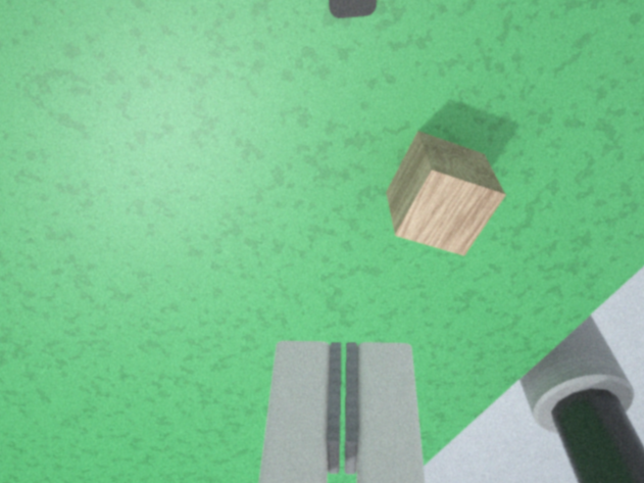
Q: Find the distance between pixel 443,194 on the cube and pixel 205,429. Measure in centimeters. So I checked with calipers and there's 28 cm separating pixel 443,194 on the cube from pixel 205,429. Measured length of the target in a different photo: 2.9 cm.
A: 28 cm
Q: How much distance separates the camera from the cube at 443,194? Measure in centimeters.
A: 24 cm
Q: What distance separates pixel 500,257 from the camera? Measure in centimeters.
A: 31 cm
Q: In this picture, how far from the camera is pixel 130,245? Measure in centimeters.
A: 30 cm
